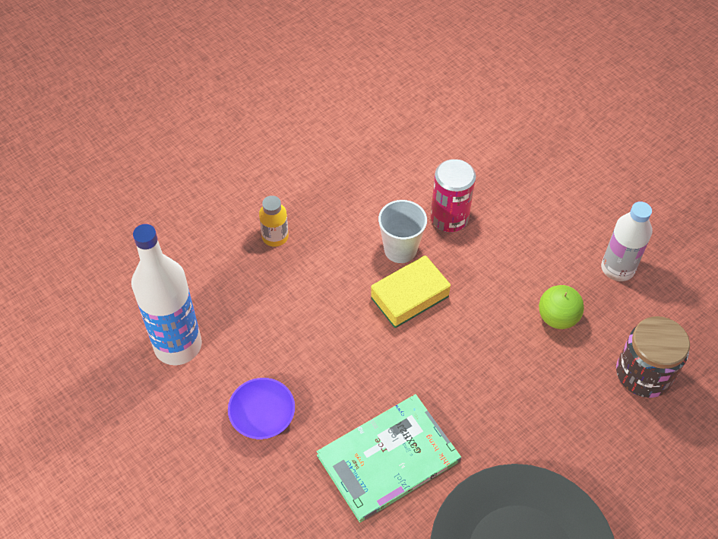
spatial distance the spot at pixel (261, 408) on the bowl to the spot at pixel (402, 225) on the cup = 0.4m
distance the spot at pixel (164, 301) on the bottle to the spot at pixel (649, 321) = 0.7m
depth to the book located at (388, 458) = 1.4m
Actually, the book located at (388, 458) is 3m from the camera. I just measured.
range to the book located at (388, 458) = 3m
